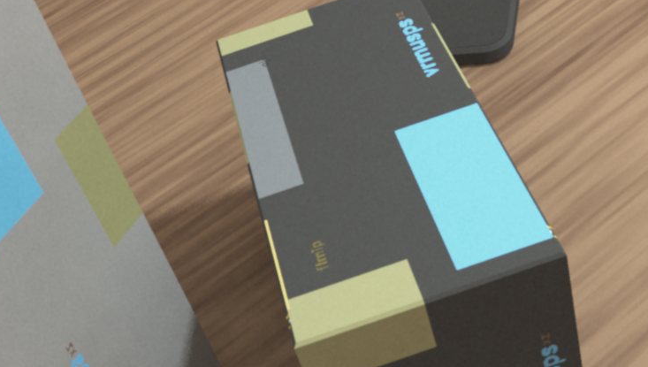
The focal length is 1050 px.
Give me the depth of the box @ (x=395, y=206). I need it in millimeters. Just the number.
250
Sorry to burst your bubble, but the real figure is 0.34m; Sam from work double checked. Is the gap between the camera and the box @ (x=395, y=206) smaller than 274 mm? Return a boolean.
false
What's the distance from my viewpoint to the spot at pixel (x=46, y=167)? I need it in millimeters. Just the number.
325
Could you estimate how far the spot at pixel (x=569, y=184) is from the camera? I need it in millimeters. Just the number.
461
